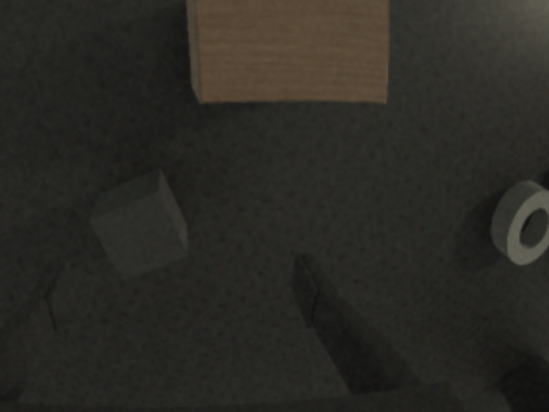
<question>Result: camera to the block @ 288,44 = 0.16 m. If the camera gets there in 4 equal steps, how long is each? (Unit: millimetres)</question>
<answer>40</answer>
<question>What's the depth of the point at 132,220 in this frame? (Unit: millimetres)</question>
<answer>199</answer>
